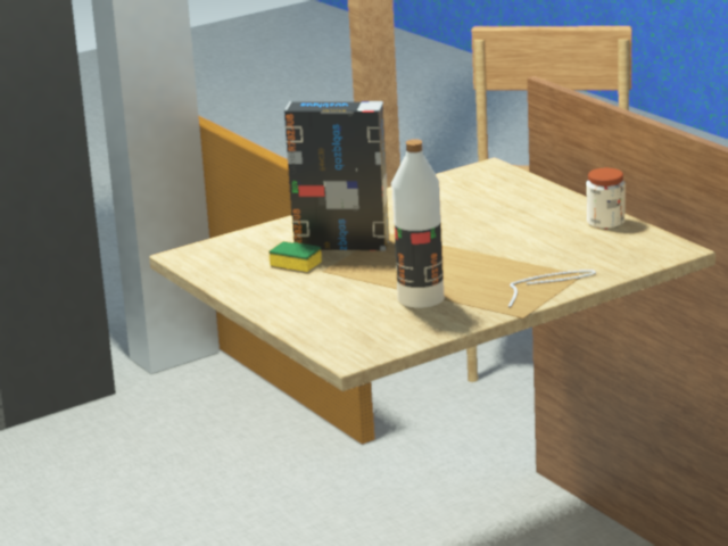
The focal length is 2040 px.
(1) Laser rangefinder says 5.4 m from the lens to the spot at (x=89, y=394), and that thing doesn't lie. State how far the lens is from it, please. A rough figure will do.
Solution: 5.4 m
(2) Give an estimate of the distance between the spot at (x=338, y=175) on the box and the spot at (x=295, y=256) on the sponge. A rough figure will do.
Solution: 0.2 m
